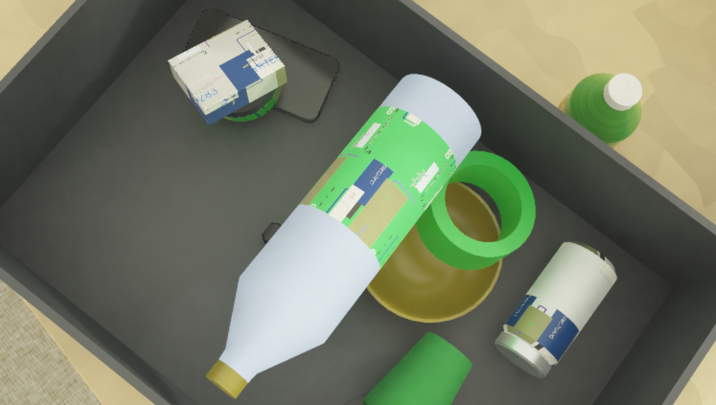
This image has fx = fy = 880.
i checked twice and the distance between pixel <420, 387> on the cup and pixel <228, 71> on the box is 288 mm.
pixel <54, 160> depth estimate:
753 mm
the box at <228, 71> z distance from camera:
695 mm
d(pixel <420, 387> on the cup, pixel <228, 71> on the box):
288 mm
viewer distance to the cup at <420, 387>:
673 mm
